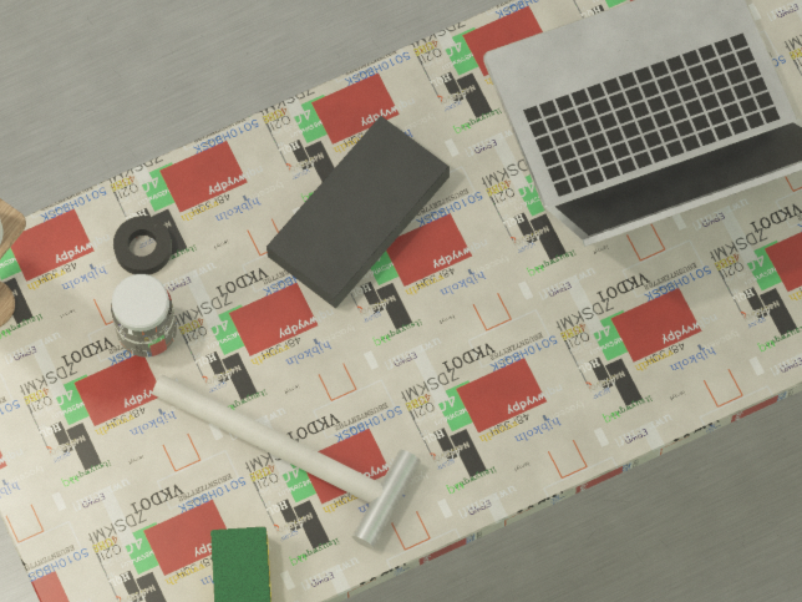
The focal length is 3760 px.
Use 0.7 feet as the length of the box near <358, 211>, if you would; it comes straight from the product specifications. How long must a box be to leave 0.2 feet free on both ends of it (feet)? 1.1 feet
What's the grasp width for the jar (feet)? 0.2 feet
